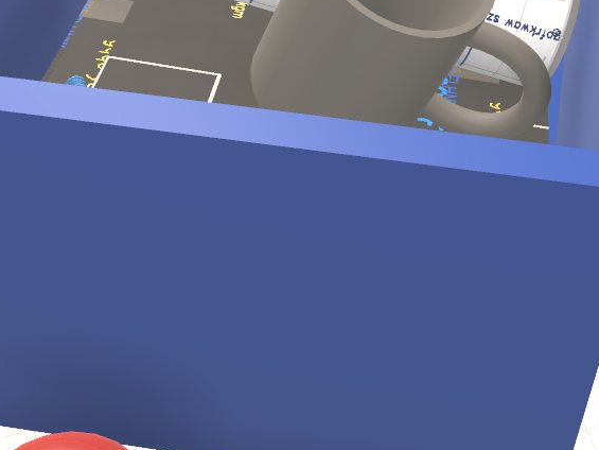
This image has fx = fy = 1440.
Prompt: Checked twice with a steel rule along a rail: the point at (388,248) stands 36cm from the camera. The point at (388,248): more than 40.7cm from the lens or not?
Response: No.

